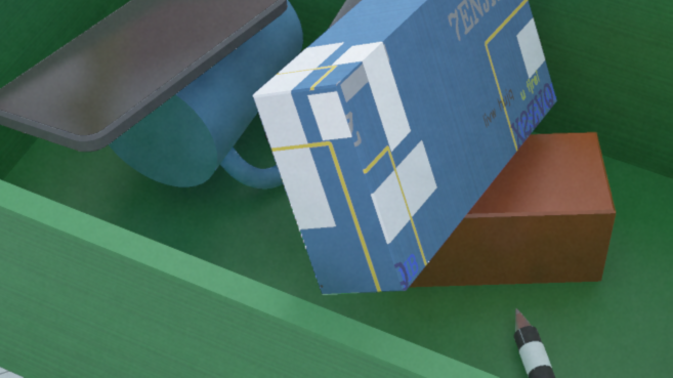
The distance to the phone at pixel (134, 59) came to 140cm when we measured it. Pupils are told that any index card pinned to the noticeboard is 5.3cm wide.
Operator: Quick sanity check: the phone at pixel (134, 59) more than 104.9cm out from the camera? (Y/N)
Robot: Y
